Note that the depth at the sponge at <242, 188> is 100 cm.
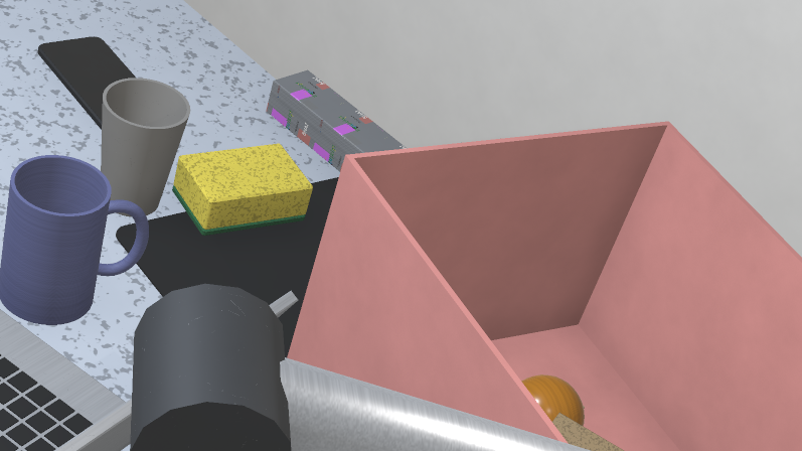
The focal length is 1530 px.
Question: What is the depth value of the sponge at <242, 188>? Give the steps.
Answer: Depth ≈ 100.0 cm (from the question)
No estimate is needed, so the answer is 100.0 cm.
